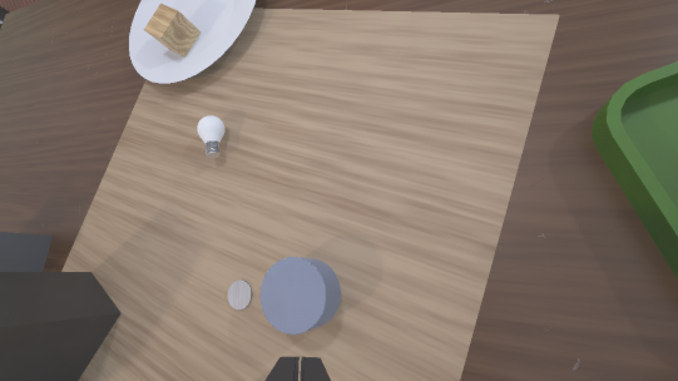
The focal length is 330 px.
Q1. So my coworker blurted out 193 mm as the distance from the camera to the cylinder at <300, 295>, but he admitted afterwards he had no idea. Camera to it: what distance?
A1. 206 mm

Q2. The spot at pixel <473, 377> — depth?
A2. 195 mm

